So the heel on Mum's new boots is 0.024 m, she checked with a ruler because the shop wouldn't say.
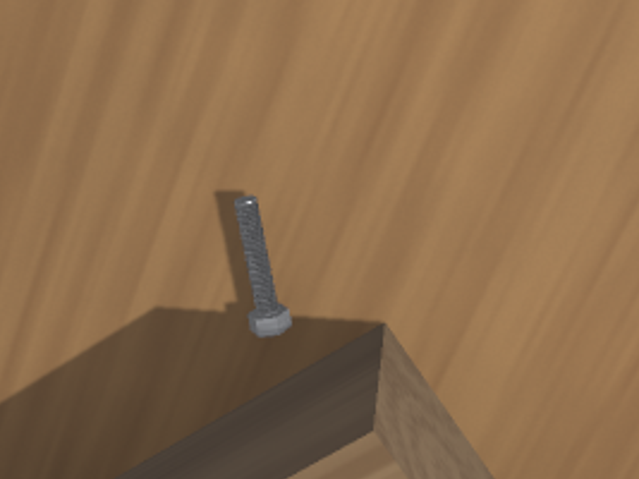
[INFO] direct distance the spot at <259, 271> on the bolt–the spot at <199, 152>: 0.027 m
